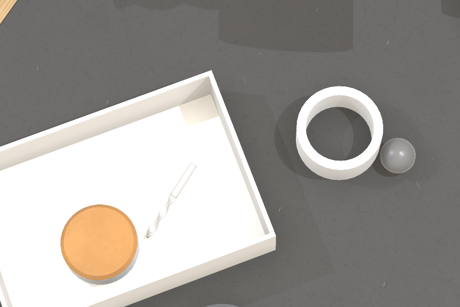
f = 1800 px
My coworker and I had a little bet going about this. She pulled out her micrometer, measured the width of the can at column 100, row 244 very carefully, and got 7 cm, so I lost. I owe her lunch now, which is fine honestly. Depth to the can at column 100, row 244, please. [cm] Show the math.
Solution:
Physical size = 7.0 cm (from the question)
Opposite edges: (65, 261), (134, 227)
Apparent size = sqrt((134 - 65)**2 + (261 - 227)**2) = 77 px
Distance = focal length * physical size / apparent size = 1800 * 7.0 / 77 = 163.6 cm
